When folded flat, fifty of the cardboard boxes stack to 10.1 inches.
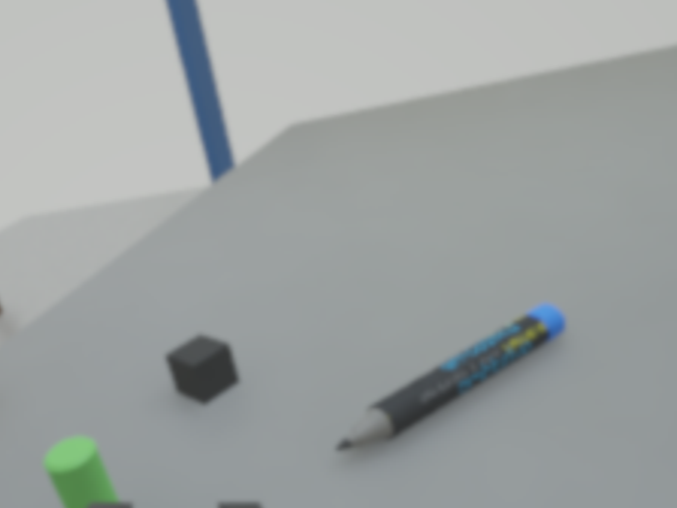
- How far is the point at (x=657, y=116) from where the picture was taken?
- 25.3 inches.
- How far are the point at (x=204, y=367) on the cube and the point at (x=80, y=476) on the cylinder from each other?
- 4.2 inches.
